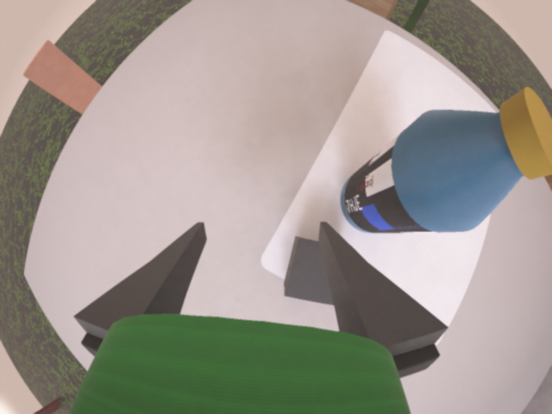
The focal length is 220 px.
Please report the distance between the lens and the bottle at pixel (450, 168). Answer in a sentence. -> Seen from the camera, the bottle at pixel (450, 168) lies at a depth of 64 millimetres.
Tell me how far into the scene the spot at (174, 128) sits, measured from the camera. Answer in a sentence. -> The distance between the lens and the spot at (174, 128) is 220 millimetres.
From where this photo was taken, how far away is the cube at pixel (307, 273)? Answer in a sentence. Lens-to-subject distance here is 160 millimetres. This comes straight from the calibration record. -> Measured from the camera, the cube at pixel (307, 273) is 160 millimetres away.
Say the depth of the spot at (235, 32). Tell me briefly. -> The scene depth at the spot at (235, 32) is 245 millimetres.
